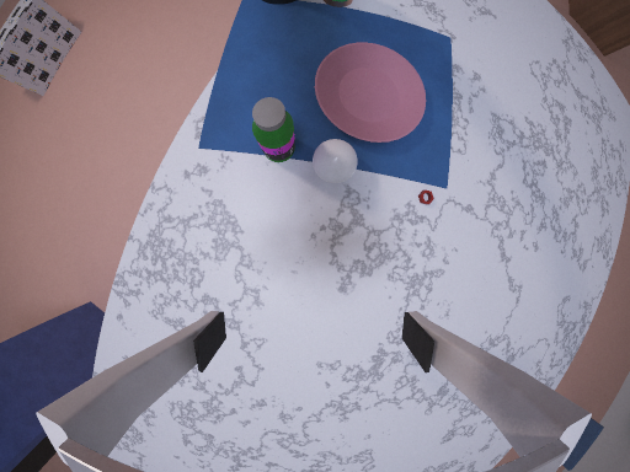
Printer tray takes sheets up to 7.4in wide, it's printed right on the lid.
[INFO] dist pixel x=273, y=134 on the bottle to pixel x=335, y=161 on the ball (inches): 3.5
